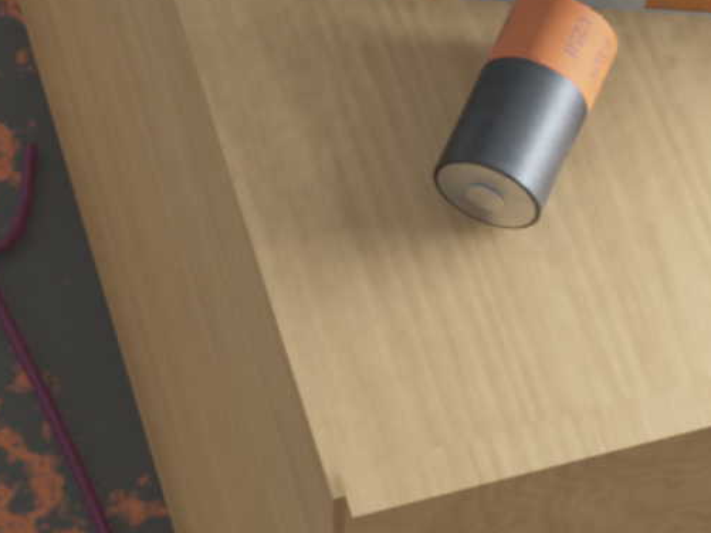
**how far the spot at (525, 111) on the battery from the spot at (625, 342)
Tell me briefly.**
7.1 centimeters

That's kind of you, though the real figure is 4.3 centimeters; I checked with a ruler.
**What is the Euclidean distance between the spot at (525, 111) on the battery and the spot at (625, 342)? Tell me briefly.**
According to the information above, 4.3 centimeters.

